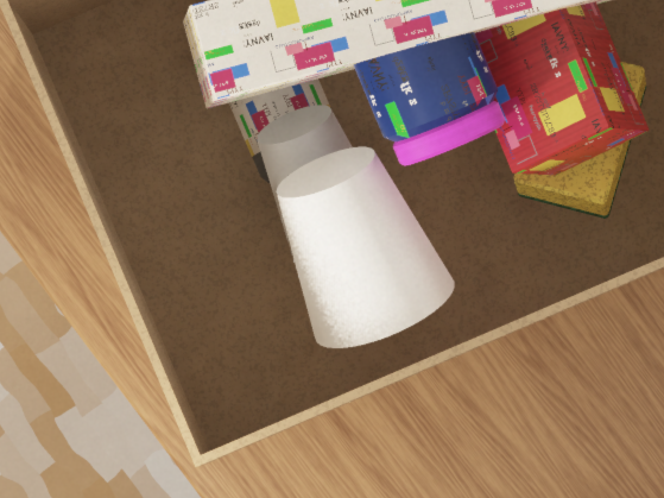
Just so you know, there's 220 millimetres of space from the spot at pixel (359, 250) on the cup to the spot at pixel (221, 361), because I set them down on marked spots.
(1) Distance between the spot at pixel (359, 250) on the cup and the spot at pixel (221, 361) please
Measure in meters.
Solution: Straight line: 0.22 m.
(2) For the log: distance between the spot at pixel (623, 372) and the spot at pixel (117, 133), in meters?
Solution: I get 0.36 m.
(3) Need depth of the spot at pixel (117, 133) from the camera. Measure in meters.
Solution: 2.55 m from the camera.
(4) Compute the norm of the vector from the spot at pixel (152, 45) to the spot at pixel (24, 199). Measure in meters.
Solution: 0.13 m
